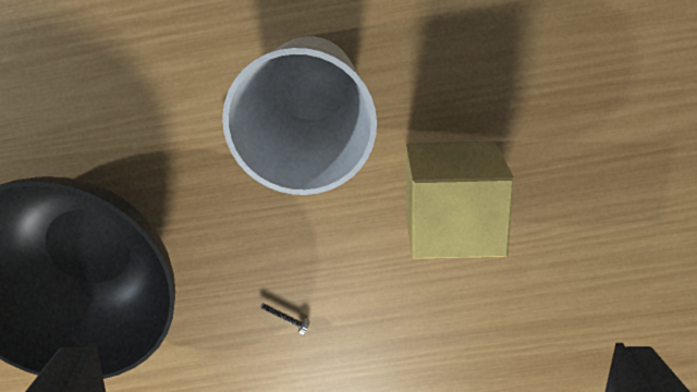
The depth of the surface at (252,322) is 495 mm.
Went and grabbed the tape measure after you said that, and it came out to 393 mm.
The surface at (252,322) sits 393 mm from the camera.
